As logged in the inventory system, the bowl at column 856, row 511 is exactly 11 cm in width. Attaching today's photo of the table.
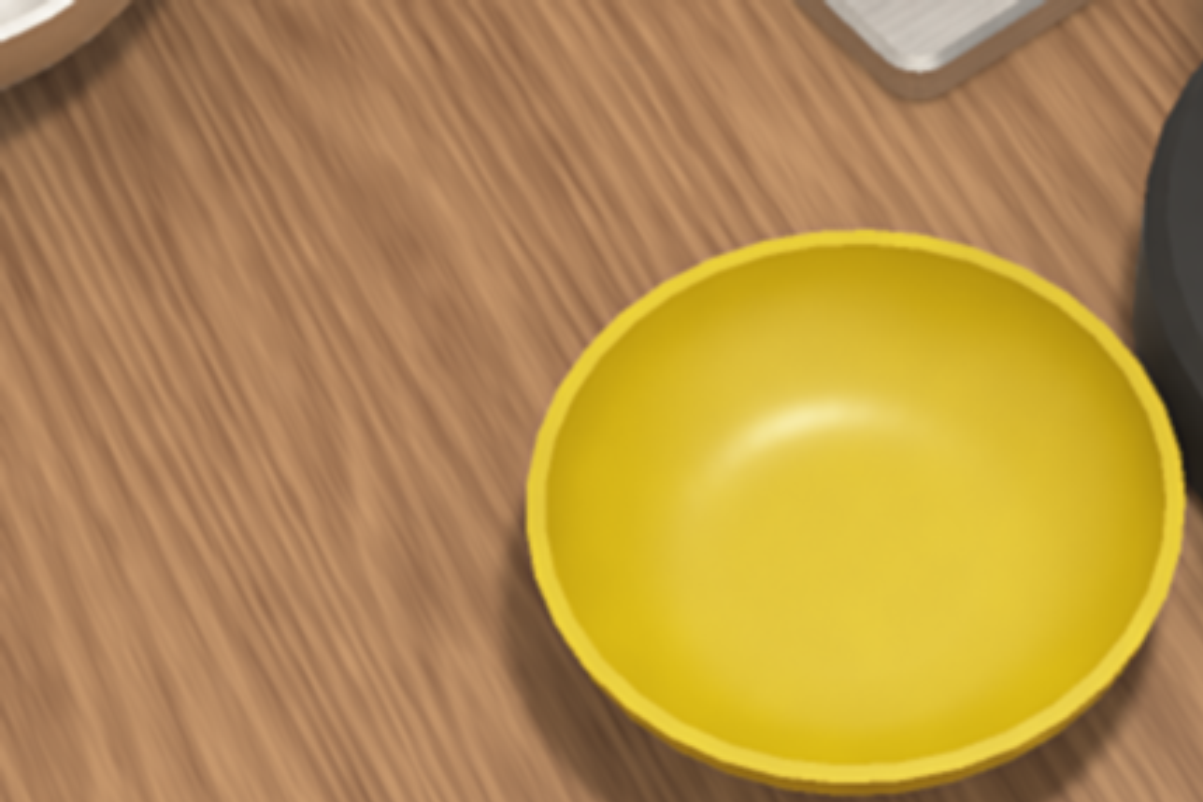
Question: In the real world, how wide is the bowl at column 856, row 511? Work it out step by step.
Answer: Physical size = 11.0 cm (from the question)
Answer: 11.0 cm
